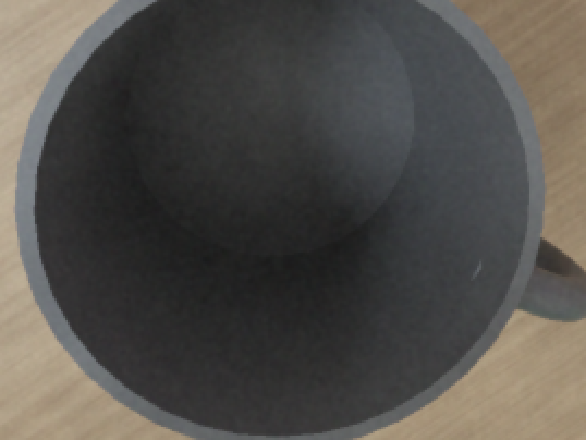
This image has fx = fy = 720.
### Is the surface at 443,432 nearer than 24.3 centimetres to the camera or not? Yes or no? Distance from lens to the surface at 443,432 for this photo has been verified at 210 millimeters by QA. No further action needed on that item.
yes

